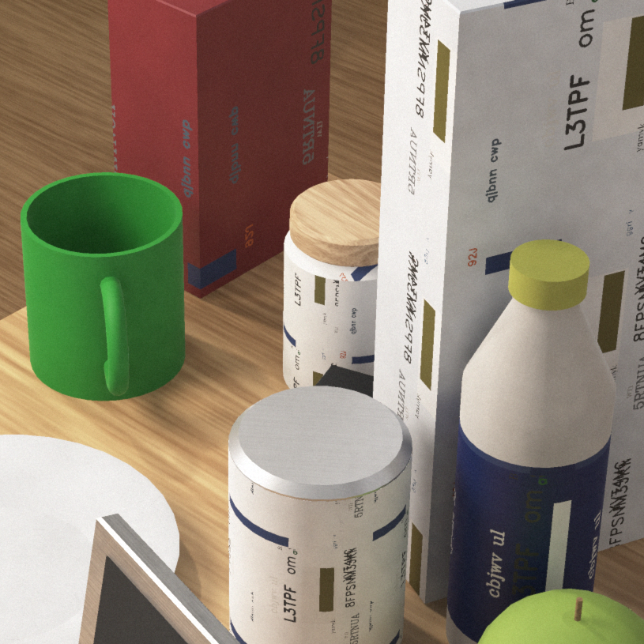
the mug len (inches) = 5
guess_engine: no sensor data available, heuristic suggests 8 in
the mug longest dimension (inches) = 5
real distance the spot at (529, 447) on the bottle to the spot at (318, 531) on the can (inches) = 3
